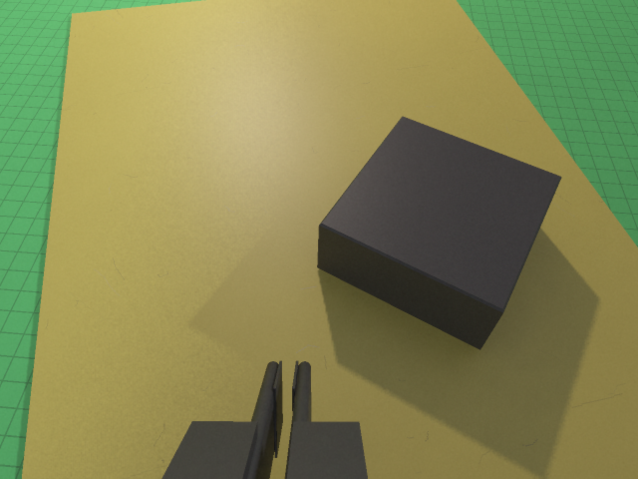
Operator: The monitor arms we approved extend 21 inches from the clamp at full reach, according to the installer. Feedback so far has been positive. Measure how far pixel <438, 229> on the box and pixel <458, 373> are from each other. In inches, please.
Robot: 2.1 inches
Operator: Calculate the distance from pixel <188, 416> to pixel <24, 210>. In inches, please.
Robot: 5 inches
